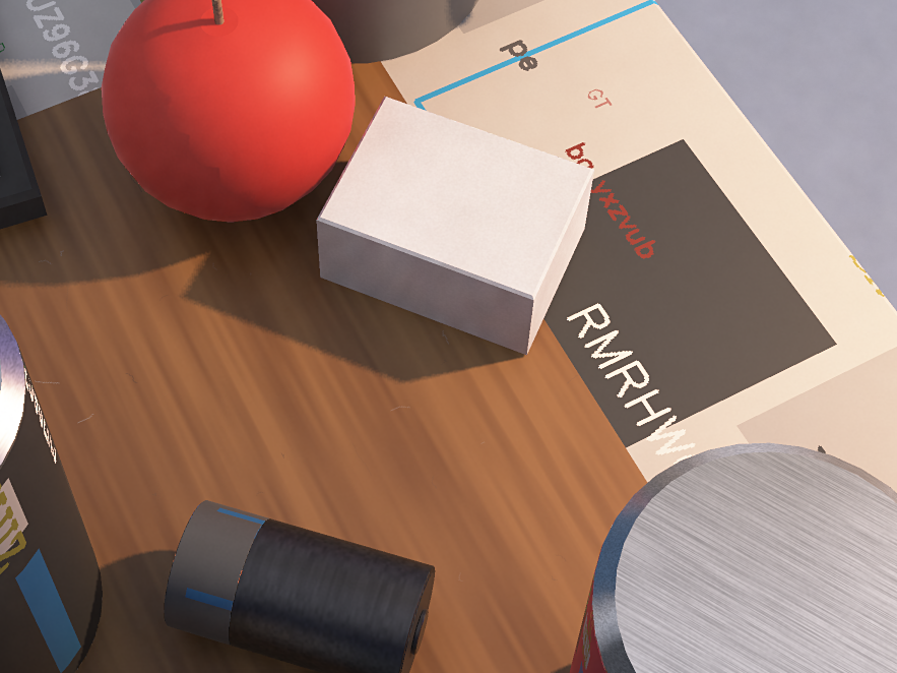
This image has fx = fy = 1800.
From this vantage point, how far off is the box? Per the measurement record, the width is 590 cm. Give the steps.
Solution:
590 cm can't be right, so I'll go by the picture.
True size ~ 6.8 cm
Opposite edges: (339, 178), (567, 264)
Size in pixels = sqrt((567 - 339)**2 + (264 - 178)**2) = 244 px
Depth = focal length * true size / size in pixels = 1800 * 6.8 / 244 = 50.2 cm
